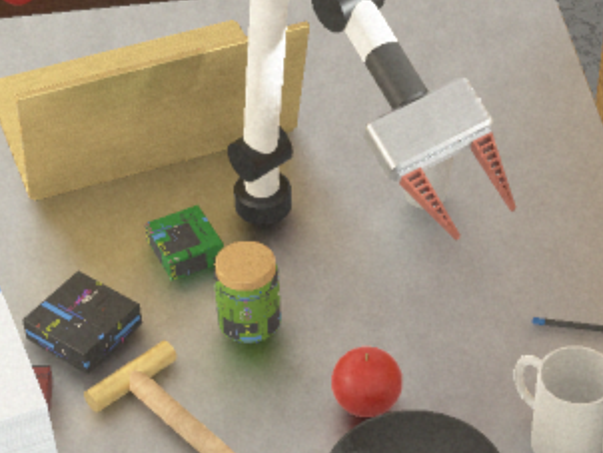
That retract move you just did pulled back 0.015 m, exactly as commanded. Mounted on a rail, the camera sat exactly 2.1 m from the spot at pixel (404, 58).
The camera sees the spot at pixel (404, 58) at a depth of 2.1 m.
